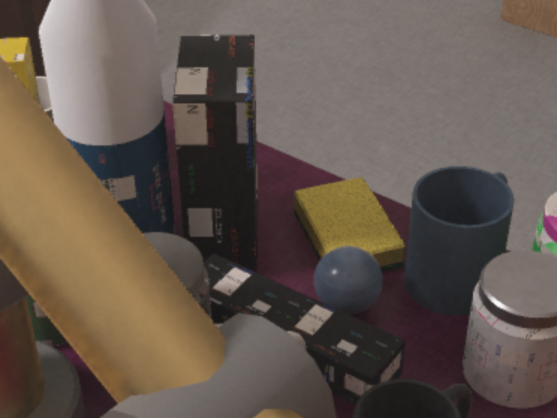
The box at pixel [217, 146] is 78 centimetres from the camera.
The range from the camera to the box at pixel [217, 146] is 78 centimetres.
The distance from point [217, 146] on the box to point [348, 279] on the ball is 13 centimetres.
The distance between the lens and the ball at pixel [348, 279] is 79 centimetres.
